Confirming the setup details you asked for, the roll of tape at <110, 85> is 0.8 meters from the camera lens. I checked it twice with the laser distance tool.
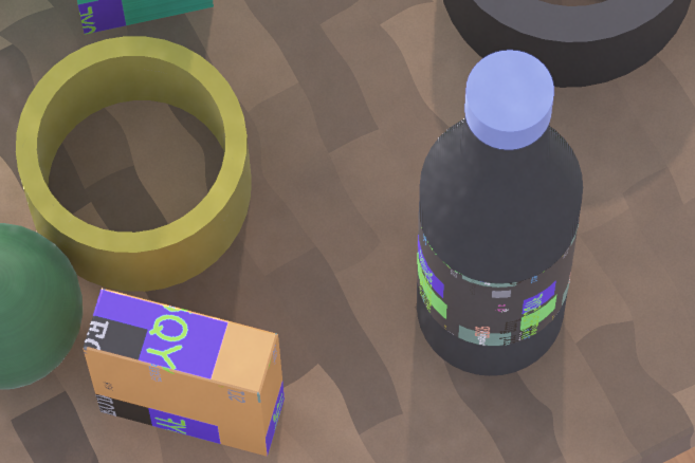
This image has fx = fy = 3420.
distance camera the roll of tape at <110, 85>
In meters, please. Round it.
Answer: 0.8 meters.
